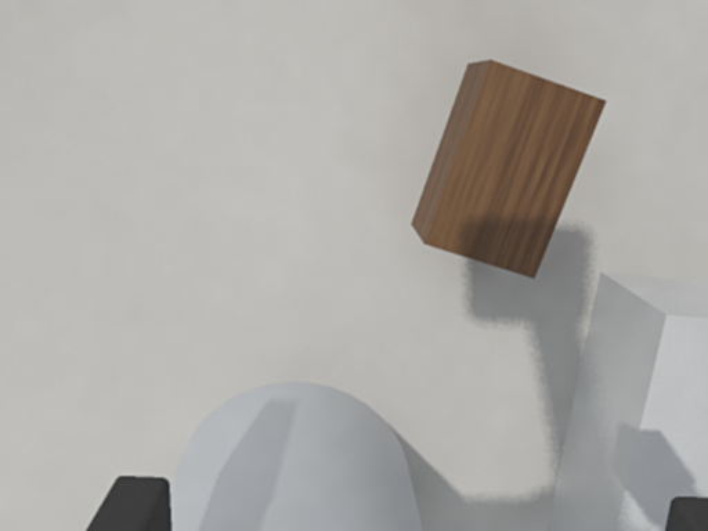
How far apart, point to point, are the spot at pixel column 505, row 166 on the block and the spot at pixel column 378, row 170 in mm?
40 millimetres.
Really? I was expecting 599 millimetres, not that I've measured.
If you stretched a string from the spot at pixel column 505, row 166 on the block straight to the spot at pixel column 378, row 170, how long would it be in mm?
40 millimetres.
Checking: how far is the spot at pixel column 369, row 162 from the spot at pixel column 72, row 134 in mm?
83 millimetres.
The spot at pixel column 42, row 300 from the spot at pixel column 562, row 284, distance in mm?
156 millimetres.
